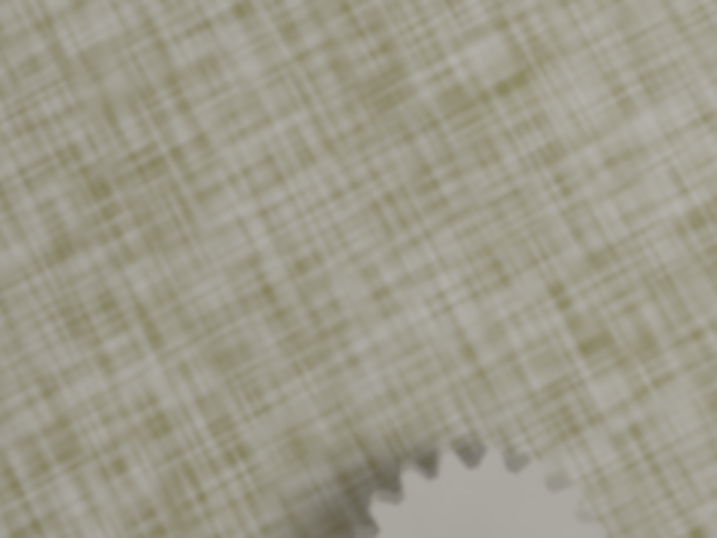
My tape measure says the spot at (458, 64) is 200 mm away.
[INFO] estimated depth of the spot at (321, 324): 198 mm
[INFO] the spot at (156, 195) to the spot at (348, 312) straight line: 35 mm
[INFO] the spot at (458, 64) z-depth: 200 mm
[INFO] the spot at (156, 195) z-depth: 200 mm
